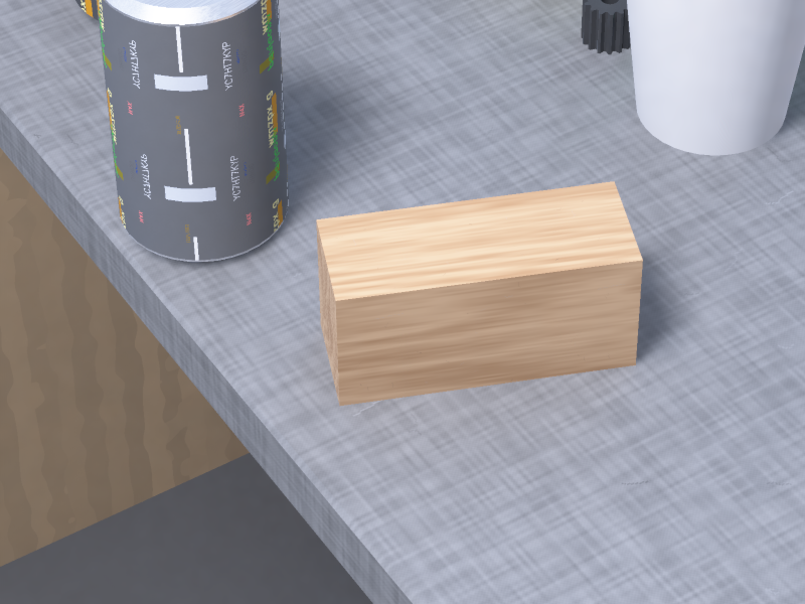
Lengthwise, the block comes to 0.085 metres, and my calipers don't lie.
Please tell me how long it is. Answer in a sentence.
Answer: It's 0.085 metres long.
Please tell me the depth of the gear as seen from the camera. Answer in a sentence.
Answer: That's 0.811 metres.
